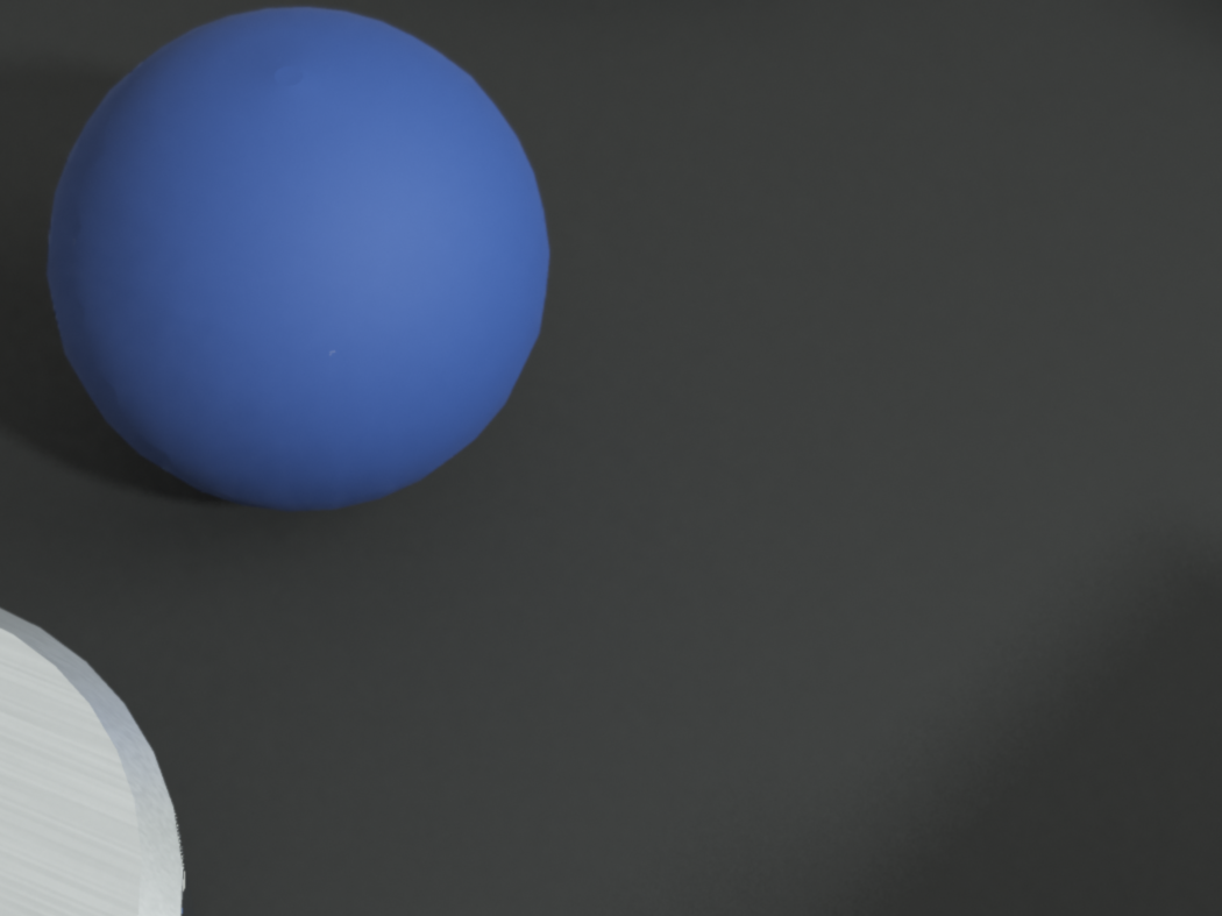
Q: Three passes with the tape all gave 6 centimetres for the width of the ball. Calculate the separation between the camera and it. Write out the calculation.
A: Physical span = 6.0 cm (as stated)
Edge pixels: (73, 147), (520, 371)
Span in pixels = sqrt((520 - 73)^2 + (371 - 147)^2) = 500 px
Focal length: about 2010 px
Distance from the camera = focal length * physical span / span in pixels = 2010 * 6.0 / 500 = 24.1 cm
